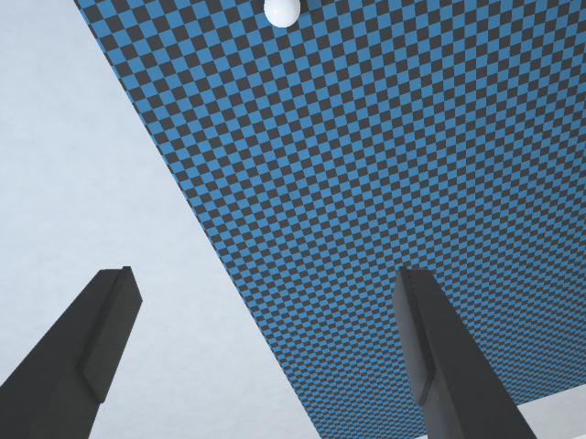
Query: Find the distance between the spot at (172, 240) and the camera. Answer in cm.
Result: I'd say 161.2 cm.
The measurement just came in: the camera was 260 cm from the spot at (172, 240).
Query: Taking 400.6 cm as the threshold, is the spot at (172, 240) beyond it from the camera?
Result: no
